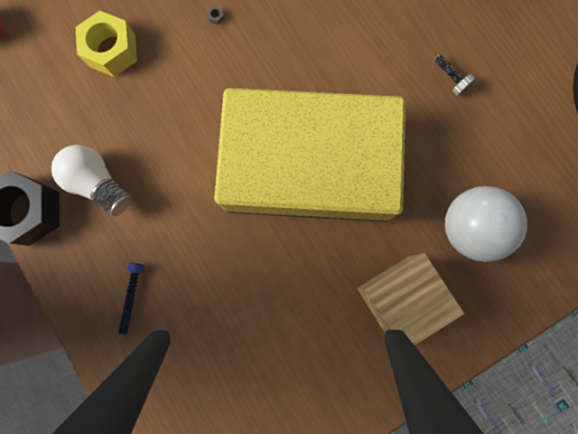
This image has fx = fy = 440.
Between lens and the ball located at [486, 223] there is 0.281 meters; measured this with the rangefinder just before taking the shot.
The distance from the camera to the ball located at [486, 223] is 0.281 meters.
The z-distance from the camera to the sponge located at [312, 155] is 0.296 meters.
